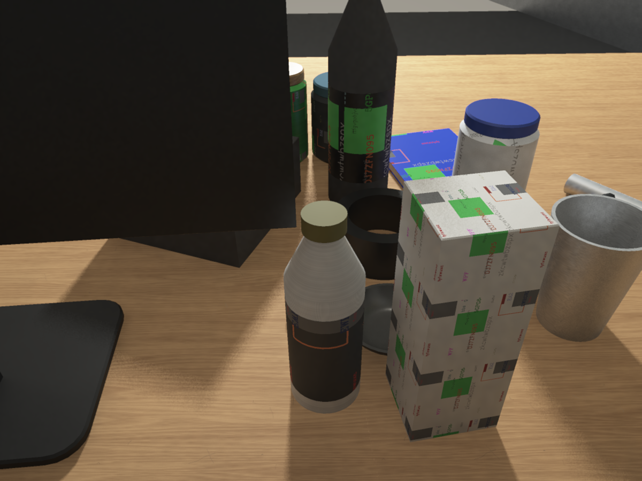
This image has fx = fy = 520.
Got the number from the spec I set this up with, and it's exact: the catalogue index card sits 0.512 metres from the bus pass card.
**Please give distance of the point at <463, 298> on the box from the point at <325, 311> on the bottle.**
Roughly 0.091 metres.

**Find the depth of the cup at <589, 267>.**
Approximately 0.414 metres.

